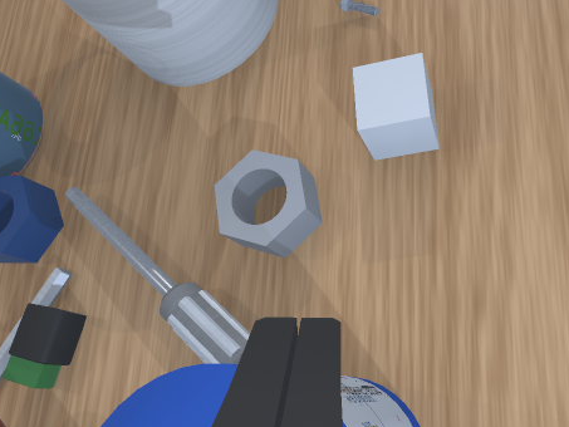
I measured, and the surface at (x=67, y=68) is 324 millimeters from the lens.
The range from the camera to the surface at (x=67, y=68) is 324 millimeters.
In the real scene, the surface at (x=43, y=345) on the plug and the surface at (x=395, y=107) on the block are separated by 179 millimeters, point to point.
